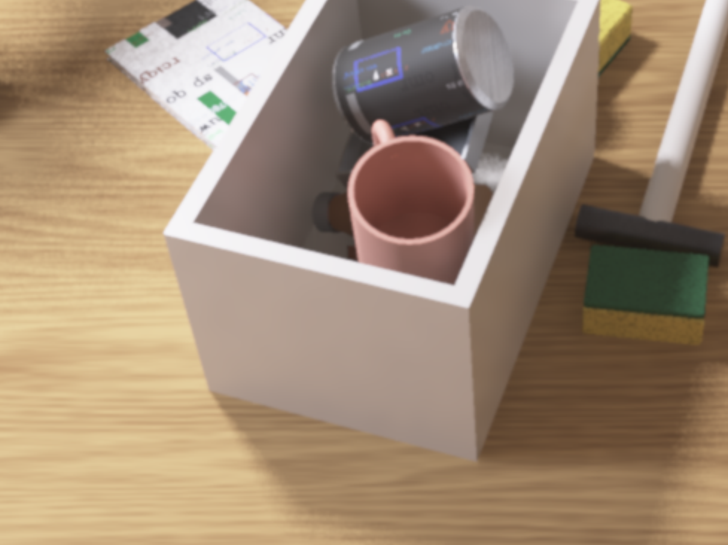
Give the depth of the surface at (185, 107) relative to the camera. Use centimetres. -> 124.3
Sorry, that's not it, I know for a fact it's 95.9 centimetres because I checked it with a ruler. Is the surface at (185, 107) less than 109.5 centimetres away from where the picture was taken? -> yes
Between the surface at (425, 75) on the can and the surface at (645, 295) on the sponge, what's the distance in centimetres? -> 17
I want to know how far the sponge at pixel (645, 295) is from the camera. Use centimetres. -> 80.5
